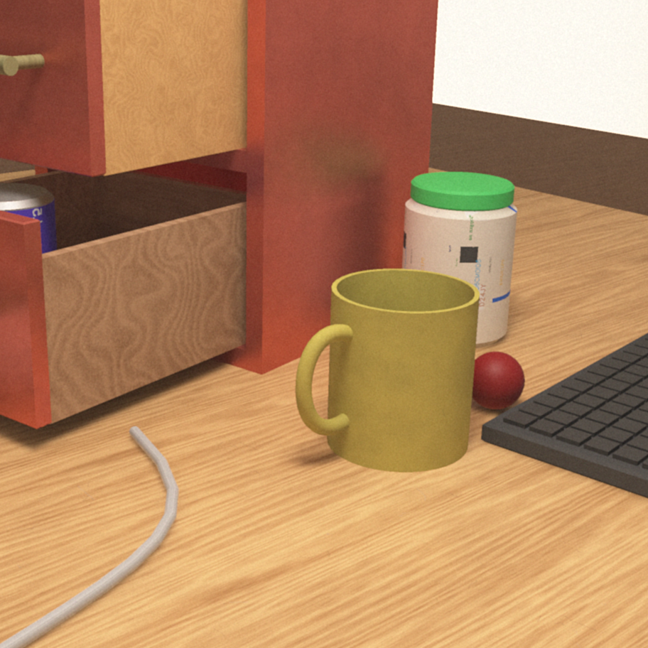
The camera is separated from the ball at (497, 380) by 74 cm.
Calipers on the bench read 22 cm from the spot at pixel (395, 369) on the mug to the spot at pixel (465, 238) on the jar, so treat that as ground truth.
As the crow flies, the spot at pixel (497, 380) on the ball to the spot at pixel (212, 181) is 42 cm.
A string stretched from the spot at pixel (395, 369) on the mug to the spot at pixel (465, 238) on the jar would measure 22 cm.
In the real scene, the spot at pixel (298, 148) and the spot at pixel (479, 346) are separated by 22 cm, point to point.
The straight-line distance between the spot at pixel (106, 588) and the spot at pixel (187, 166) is 56 cm.
